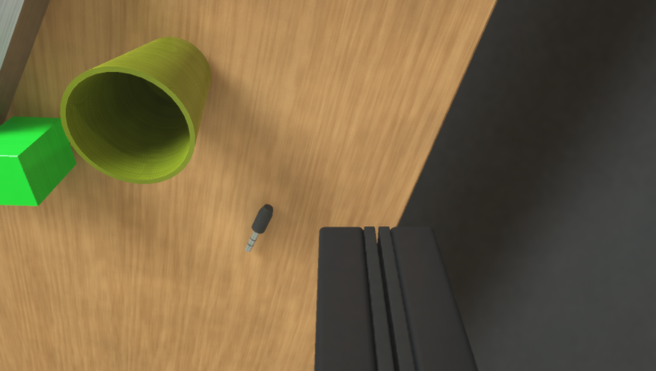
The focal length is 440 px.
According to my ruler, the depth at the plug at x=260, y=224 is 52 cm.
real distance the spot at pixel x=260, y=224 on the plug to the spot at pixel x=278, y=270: 9 cm
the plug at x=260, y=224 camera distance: 52 cm
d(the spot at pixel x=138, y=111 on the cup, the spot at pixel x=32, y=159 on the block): 11 cm
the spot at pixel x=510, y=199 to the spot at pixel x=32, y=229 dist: 79 cm
